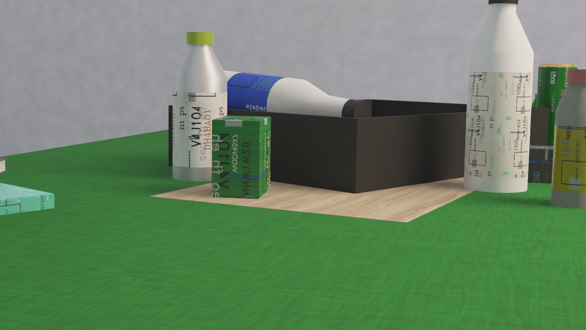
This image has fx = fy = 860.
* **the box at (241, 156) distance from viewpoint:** 813 mm
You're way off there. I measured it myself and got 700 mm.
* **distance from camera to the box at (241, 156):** 700 mm
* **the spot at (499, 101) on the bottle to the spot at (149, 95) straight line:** 2632 mm
